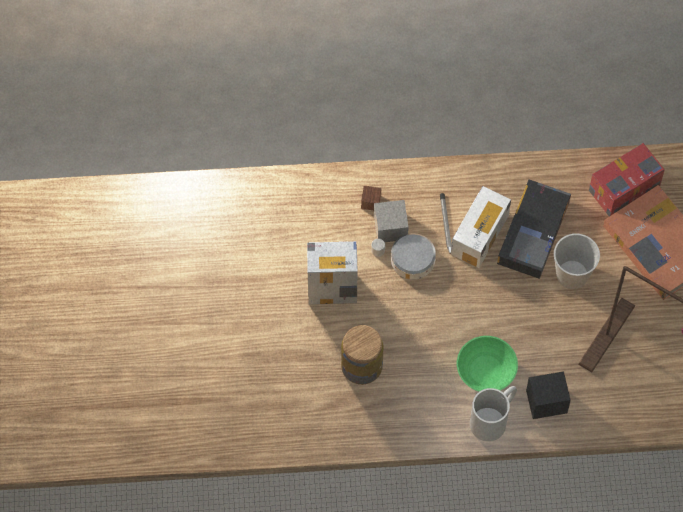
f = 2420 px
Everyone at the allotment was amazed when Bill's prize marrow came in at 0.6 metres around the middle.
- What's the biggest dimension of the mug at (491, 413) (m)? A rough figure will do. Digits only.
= 0.1
